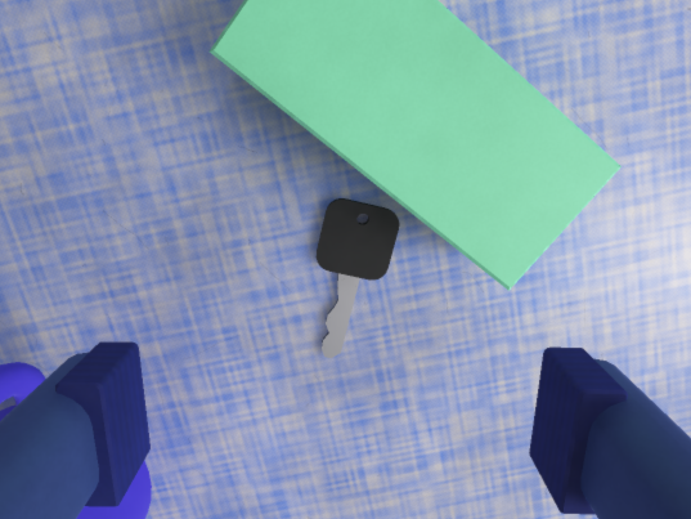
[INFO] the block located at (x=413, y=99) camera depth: 11.8 centimetres
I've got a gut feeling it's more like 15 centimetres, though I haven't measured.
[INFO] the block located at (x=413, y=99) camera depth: 11.8 centimetres
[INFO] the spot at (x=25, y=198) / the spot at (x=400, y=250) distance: 13.1 centimetres
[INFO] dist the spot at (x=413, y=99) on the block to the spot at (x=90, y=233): 12 centimetres
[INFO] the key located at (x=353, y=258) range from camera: 16.7 centimetres
